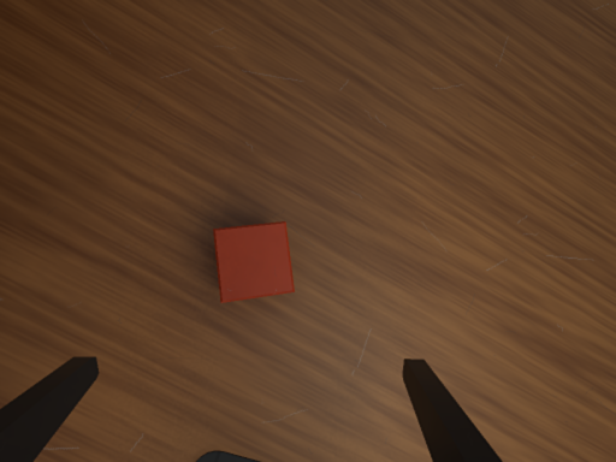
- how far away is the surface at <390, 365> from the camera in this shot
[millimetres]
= 236
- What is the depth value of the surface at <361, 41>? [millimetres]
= 267
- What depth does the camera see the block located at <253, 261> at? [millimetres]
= 186
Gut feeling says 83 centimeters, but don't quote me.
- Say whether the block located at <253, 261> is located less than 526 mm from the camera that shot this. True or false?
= True
